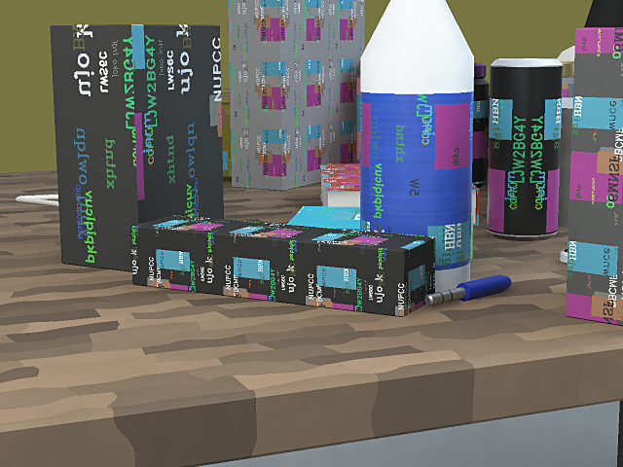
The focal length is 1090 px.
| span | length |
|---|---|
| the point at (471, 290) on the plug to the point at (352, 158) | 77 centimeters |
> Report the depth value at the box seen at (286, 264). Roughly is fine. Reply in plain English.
82 centimeters.
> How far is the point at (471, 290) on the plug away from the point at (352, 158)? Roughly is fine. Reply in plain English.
77 centimeters, as you mentioned.
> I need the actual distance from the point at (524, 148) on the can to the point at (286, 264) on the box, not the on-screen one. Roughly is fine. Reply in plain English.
It comes to 34 centimeters.
